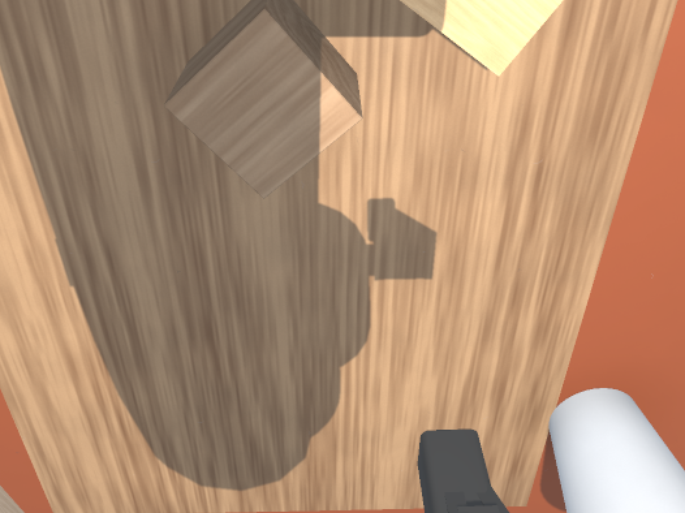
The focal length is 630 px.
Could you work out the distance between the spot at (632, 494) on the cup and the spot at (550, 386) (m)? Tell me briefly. approx 0.083 metres
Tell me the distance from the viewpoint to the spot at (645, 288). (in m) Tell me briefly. Looks like 0.353 metres.
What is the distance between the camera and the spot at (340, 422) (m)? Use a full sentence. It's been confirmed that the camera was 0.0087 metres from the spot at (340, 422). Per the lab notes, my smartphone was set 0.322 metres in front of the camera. Roughly 0.41 metres. The 0.0087 metres figure must have the wrong number or unit.
